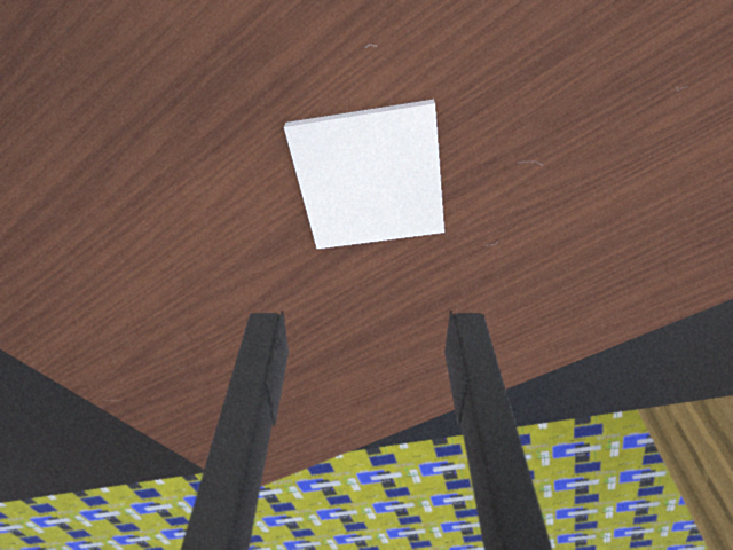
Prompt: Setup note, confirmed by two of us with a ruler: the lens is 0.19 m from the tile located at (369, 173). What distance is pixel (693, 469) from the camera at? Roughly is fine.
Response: About 0.94 m.

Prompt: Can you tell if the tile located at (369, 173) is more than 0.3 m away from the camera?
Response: No.

